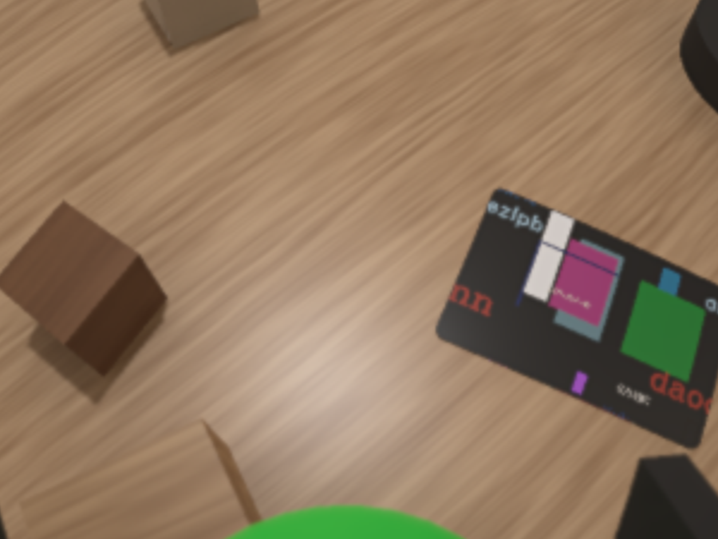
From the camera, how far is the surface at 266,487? Roughly 17.4 cm.
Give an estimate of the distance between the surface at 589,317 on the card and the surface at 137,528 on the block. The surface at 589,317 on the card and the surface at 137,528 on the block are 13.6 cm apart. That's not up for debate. 13.6 cm
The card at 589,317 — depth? The depth is 19.4 cm.
